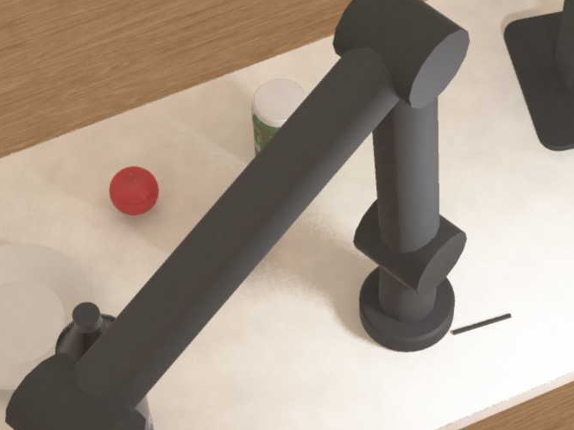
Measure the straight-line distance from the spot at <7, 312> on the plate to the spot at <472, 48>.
2.4 feet.
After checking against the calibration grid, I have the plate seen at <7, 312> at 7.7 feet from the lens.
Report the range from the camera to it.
7.7 feet.
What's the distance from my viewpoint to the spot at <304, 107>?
5.9 feet.
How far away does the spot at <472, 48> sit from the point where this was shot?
8.4 feet.
